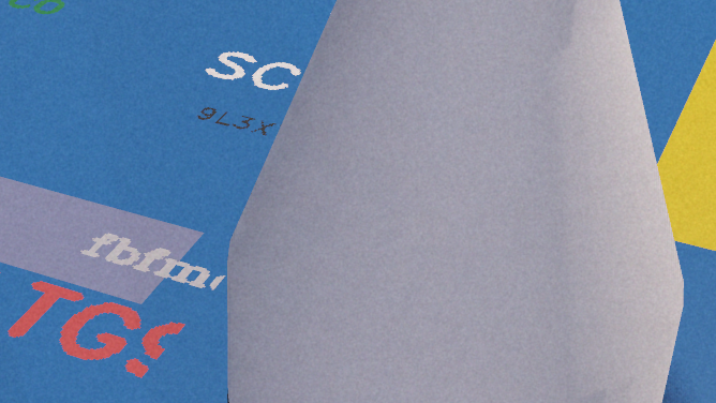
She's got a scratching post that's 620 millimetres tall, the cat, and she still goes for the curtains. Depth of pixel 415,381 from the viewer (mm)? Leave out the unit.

173

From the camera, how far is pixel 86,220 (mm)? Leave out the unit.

444

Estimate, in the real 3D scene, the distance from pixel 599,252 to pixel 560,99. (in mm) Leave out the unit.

19

